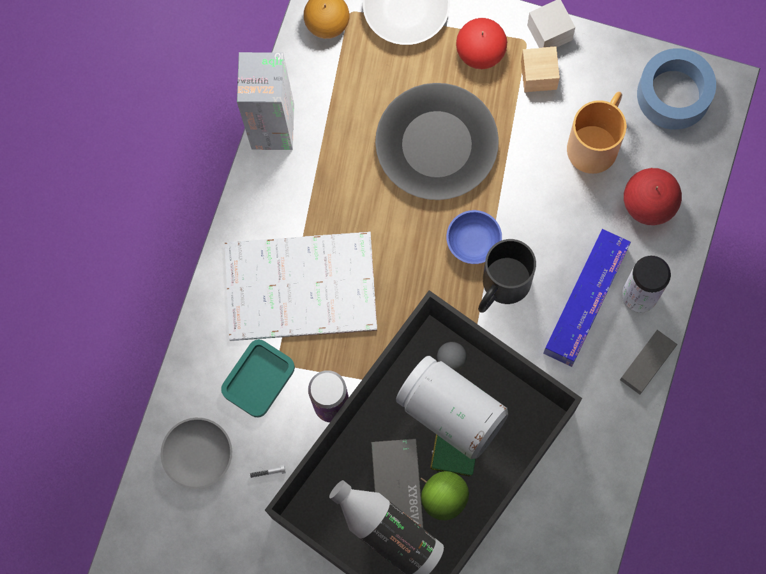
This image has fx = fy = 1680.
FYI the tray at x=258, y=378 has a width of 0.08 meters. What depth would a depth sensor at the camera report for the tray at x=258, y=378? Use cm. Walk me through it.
Real size ≈ 8.0 cm, as given
Opposite edges: (236, 363), (279, 392)
Apparent size = √((279 − 236)² + (392 − 363)²) = 52 px
Depth = focal length × real size ÷ apparent size = 1680 × 8.0 ÷ 52 = 258.5 cm
